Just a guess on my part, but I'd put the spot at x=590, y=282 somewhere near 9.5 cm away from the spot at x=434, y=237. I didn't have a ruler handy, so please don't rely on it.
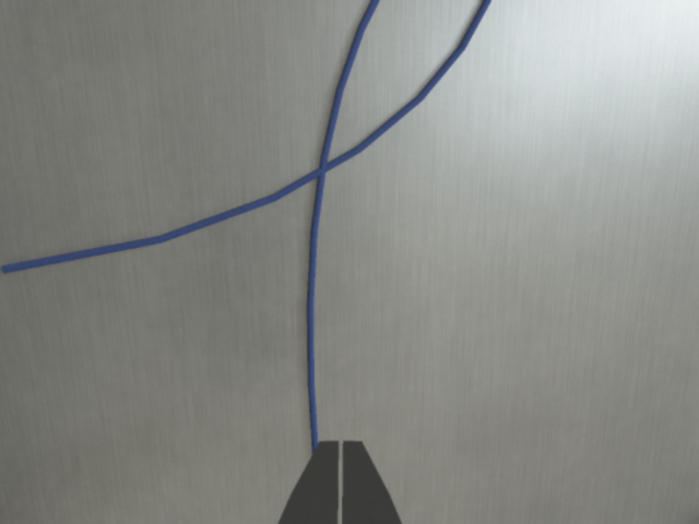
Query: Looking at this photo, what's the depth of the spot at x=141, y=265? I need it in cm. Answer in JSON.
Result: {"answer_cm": 17.3}
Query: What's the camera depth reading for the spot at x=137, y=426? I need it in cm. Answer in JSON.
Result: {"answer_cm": 18.6}
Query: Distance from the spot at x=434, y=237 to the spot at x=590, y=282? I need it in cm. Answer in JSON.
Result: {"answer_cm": 8.2}
